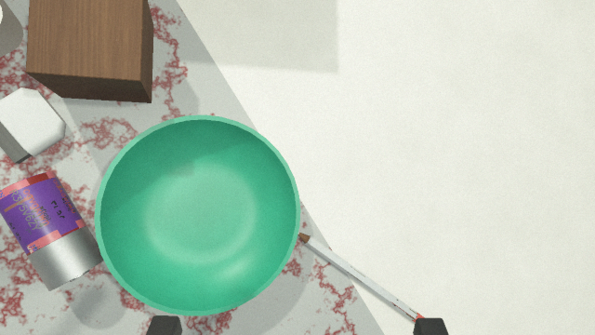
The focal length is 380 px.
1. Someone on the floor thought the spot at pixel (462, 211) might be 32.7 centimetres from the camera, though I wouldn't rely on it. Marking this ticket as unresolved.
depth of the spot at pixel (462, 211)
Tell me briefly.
It's about 31.5 centimetres away.
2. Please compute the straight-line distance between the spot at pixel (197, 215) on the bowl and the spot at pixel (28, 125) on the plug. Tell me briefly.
~11.4 centimetres
